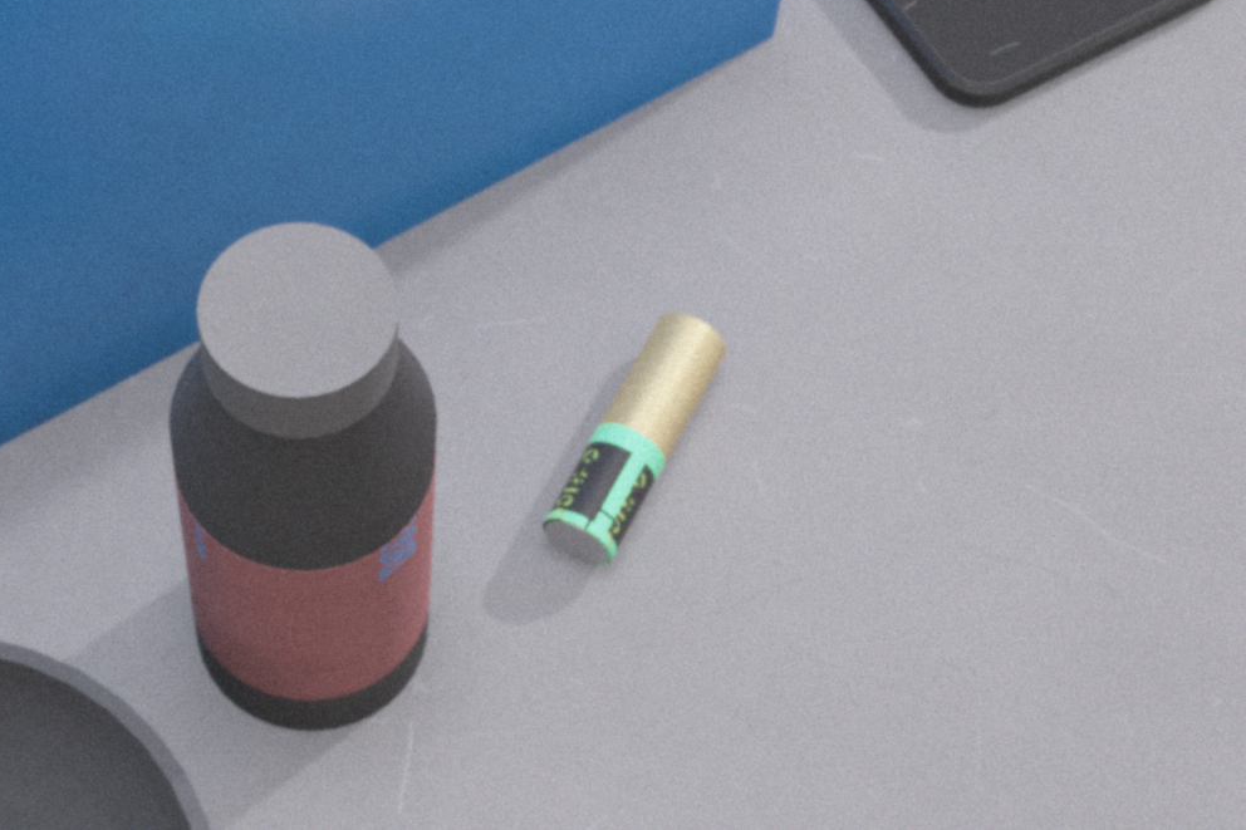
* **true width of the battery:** 1.4cm.
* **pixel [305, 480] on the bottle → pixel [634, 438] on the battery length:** 10.8cm.
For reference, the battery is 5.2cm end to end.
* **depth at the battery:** 52.6cm.
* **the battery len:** 5.2cm.
